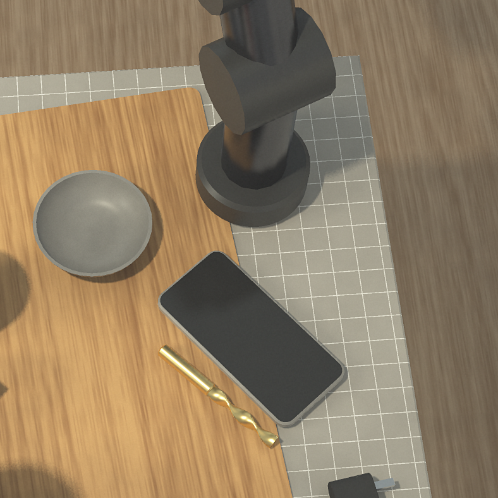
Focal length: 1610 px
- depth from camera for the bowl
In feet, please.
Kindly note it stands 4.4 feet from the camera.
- 4.4 feet
